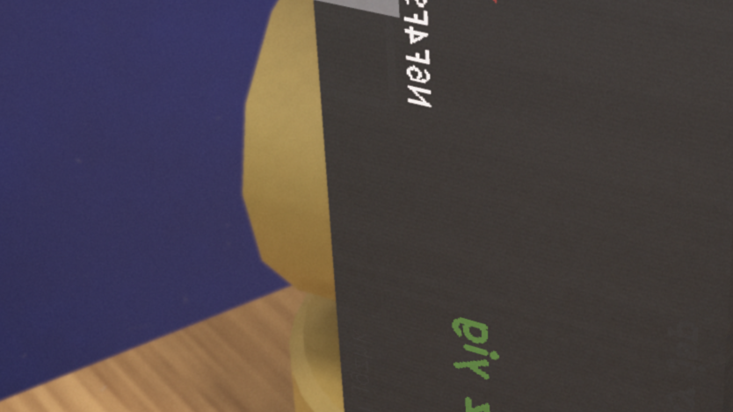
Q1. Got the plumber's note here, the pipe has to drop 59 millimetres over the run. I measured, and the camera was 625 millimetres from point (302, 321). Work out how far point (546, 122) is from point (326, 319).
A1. 369 millimetres.

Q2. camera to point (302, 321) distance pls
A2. 625 millimetres.

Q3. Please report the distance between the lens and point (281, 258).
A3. 581 millimetres.

